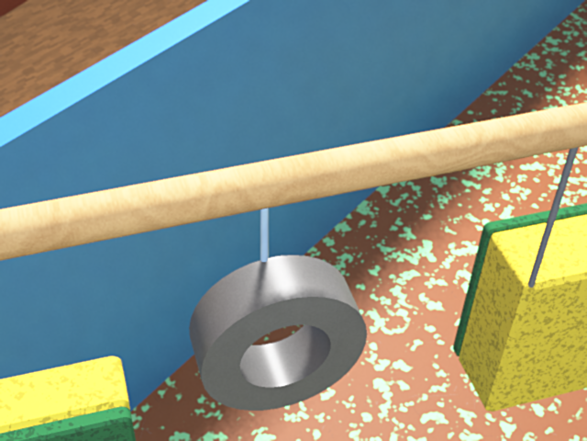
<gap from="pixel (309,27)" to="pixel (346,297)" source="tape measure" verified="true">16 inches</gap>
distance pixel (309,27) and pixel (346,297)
16 inches
